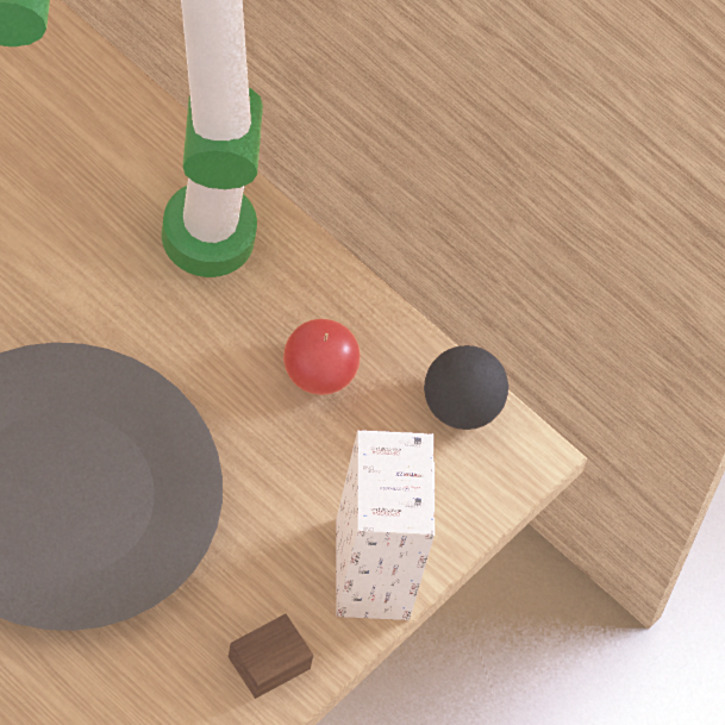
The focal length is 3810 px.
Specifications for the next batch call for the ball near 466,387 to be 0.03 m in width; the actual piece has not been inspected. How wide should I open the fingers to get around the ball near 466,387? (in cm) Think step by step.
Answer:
Depth ≈ 319.0 cm
Edge pixels: (424, 387), (507, 387)
Size in the image = 507 - 424 = 83 px
Actual size = depth * size in the image / focal length = 319.0 * 83 / 3810 = 6.9 cm
